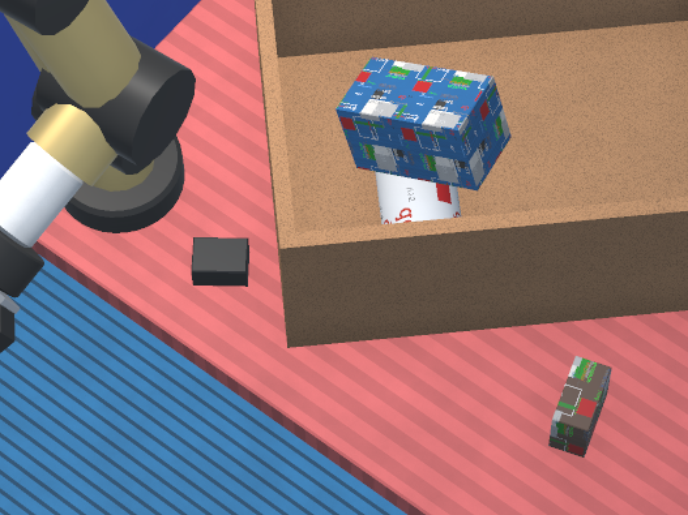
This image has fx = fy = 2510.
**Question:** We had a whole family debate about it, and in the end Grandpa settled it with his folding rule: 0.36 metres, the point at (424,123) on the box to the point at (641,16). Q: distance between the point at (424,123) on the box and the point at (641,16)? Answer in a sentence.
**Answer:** Measured point to point, the point at (424,123) on the box and the point at (641,16) are 0.36 metres apart.

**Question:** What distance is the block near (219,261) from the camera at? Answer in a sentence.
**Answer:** In camera coordinates, the block near (219,261) has a depth of 2.39 metres.

